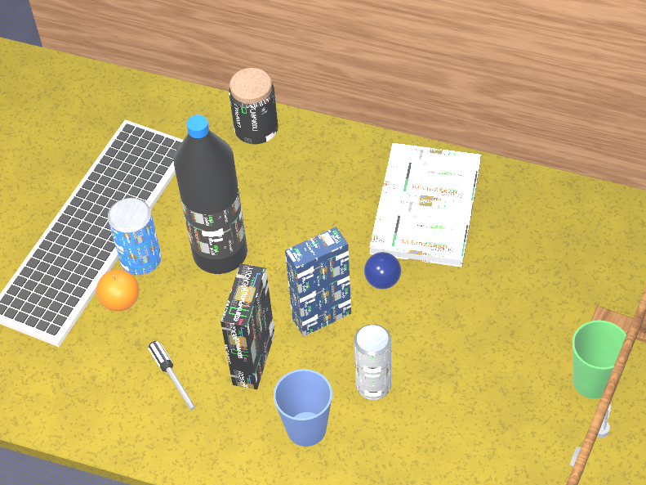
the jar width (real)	0.07m
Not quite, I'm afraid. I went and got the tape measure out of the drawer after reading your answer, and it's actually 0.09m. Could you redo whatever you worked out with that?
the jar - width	0.09m
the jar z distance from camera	2.8m
